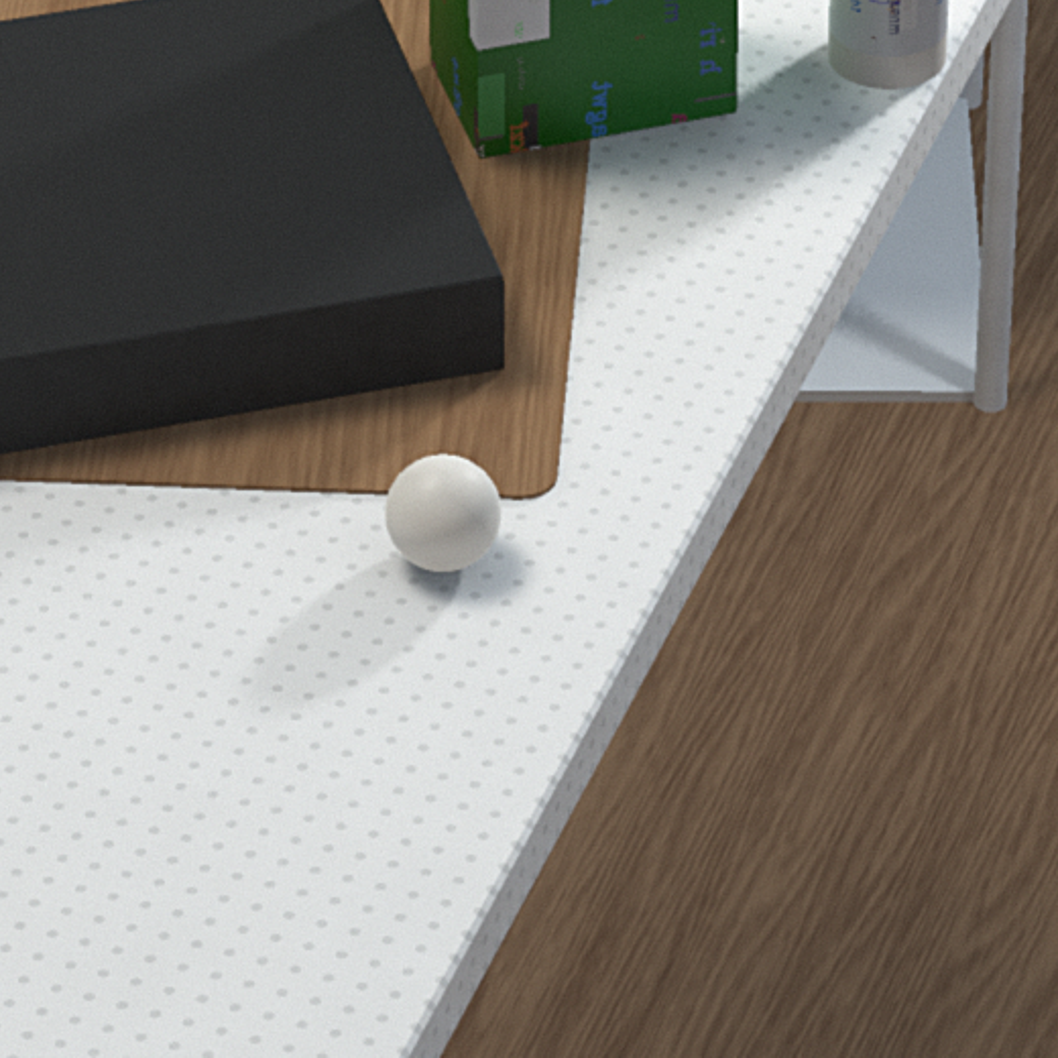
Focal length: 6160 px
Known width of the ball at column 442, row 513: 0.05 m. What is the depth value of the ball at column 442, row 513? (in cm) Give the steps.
Actual size = 5.0 cm (as stated)
Endpoints: (385, 513), (499, 513)
Apparent size = 499 - 385 = 114 px
Distance = focal length × actual size / apparent size = 6160 × 5.0 / 114 = 270.2 cm
